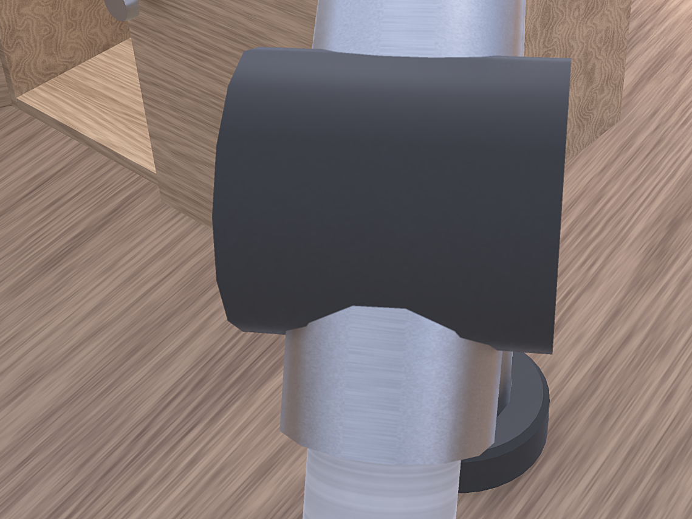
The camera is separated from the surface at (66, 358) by 86.2 centimetres.
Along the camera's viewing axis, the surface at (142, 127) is 105.8 centimetres out.
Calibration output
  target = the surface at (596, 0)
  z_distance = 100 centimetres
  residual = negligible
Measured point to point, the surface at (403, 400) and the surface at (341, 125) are 8.2 centimetres apart.
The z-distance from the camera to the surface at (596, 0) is 100 centimetres.
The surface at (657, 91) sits 115.1 centimetres from the camera.
